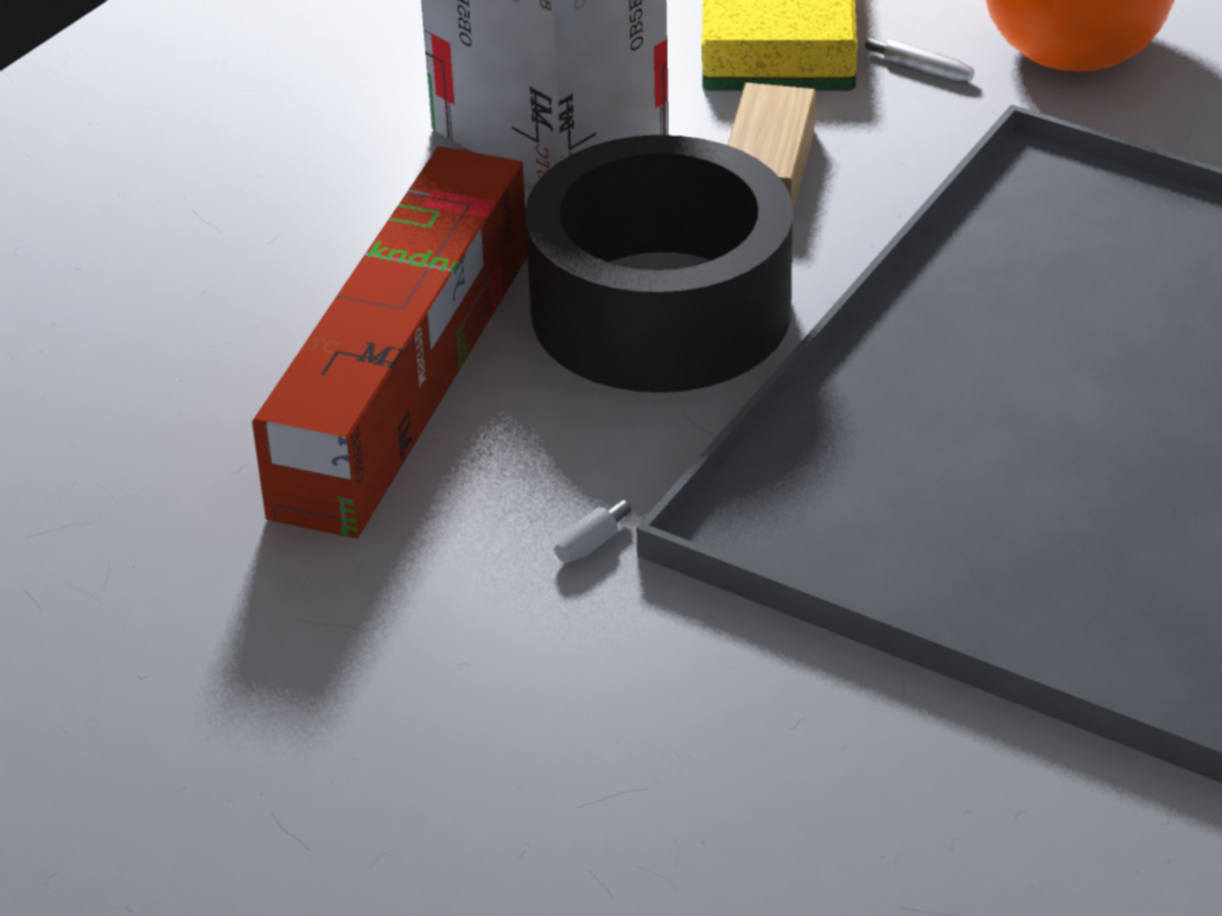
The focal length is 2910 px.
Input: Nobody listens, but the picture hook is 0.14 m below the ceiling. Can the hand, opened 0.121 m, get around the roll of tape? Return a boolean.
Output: true
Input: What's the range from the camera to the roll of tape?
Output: It's 1.075 m away.
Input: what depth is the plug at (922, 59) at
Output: Estimated at 1.262 m.
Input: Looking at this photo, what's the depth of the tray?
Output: I'd say 1.071 m.
